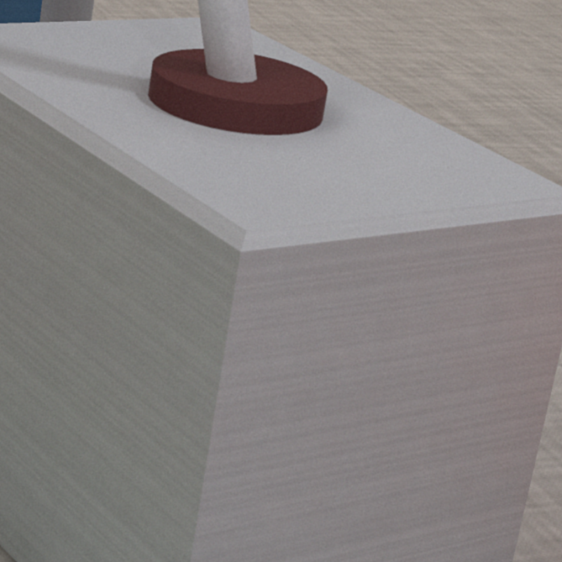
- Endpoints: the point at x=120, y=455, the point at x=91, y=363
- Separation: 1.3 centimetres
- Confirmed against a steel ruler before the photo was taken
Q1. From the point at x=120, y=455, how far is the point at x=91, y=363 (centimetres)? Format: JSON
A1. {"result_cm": 1.3}

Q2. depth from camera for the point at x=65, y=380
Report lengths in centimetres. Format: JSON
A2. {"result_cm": 25.9}

